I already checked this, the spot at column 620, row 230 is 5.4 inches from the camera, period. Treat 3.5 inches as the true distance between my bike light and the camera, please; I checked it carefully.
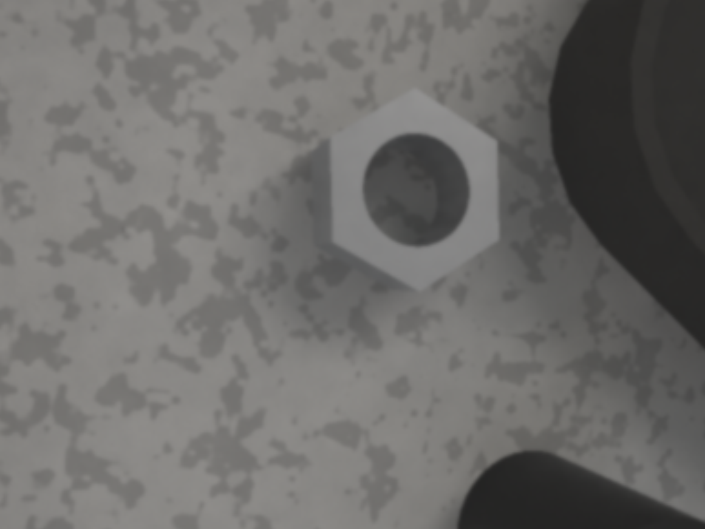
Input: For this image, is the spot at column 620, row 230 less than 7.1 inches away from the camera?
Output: yes
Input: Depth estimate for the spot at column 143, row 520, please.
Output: 4.9 inches
